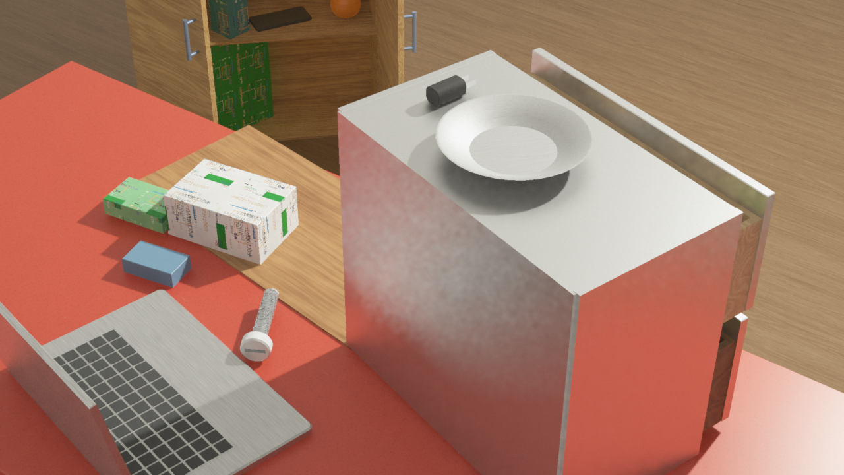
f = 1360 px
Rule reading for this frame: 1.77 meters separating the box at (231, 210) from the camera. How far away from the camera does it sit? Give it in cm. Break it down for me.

Depth = 177.0 cm (given)
So the depth is 177.0 cm.
